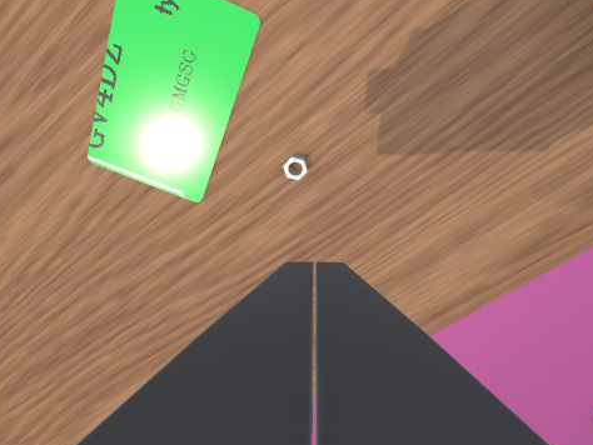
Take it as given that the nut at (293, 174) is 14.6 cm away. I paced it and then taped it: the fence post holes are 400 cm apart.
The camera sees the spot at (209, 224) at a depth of 16.1 cm.
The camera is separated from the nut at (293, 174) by 14.6 cm.
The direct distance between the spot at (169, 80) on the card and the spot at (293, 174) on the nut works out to 5.5 cm.
